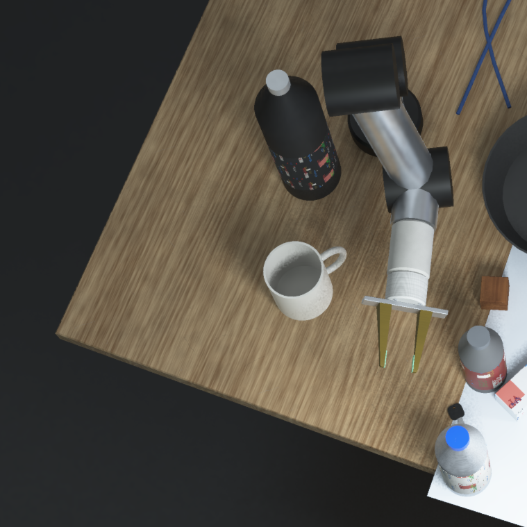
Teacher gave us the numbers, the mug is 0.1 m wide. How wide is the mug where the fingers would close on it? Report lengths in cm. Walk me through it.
Real span ~ 10.0 cm (from the question)
Answer: 10.0 cm
